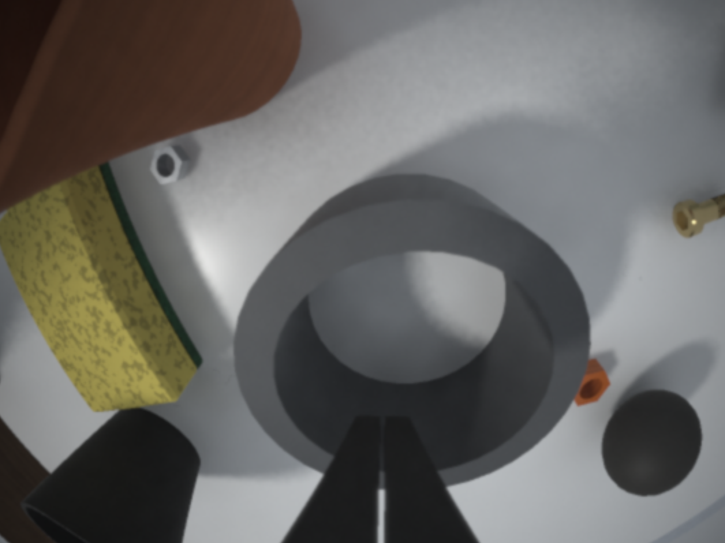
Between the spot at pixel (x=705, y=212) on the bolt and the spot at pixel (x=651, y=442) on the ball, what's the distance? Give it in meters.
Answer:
0.102 m
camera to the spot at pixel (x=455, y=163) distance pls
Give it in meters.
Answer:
0.112 m
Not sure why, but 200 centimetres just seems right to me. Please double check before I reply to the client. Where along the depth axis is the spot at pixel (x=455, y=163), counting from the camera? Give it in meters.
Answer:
0.112 m
